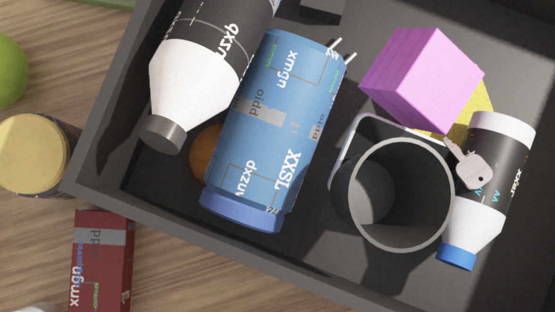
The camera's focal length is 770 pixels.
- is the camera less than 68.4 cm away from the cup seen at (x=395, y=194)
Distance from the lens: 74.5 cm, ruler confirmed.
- No
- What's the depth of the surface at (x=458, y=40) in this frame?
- Approximately 84.4 cm
